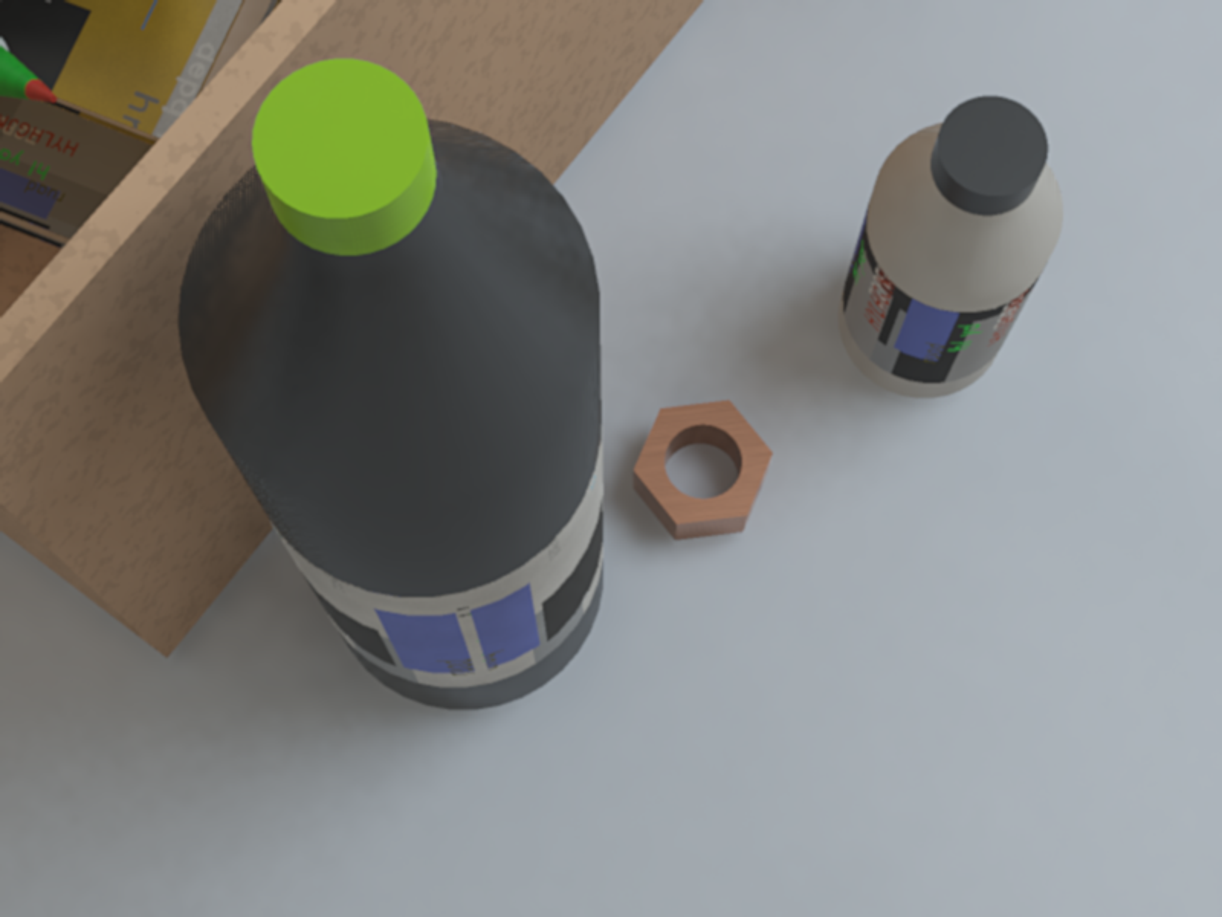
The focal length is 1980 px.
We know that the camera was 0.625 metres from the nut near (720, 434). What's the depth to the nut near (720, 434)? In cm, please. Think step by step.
Depth ≈ 62.5 cm, as given
So the depth is 62.5 cm.
